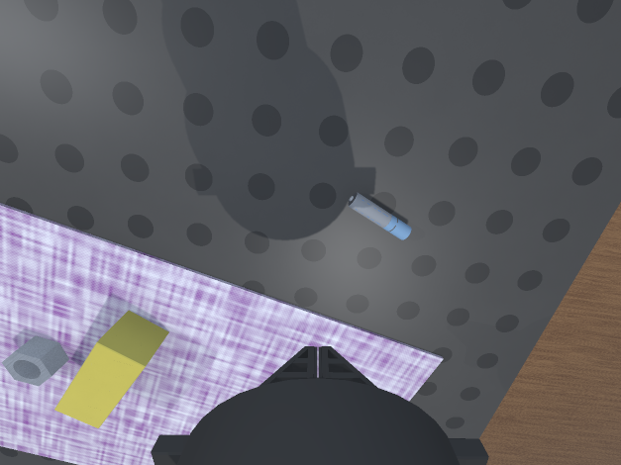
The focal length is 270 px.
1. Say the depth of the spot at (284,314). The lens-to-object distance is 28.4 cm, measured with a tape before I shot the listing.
28.4 cm
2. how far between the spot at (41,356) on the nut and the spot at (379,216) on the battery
37 cm
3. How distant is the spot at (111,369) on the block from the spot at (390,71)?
35.1 cm
